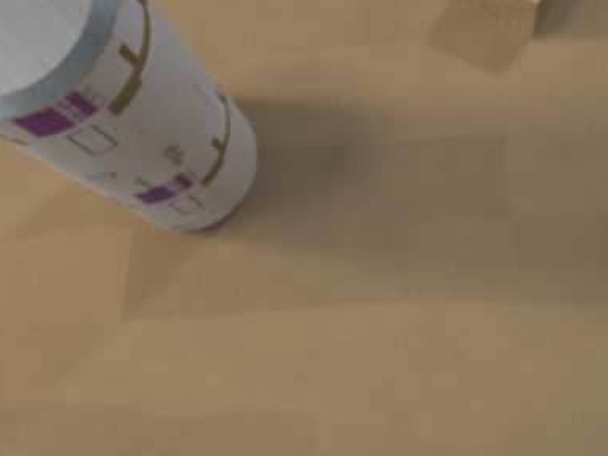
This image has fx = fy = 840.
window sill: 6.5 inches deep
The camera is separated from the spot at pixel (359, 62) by 12 inches.
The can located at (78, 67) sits 7 inches from the camera.
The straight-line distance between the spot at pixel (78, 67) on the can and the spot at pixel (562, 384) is 7 inches.
